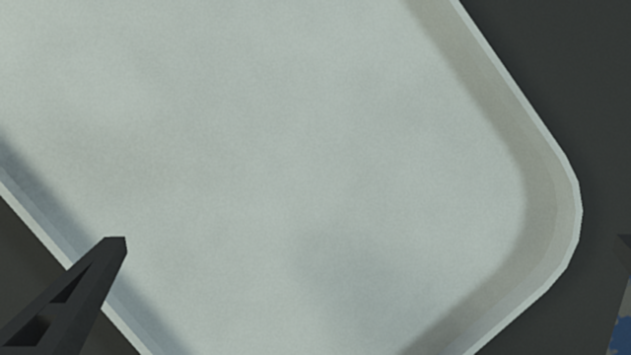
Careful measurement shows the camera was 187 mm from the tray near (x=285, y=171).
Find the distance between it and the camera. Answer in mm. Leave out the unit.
187
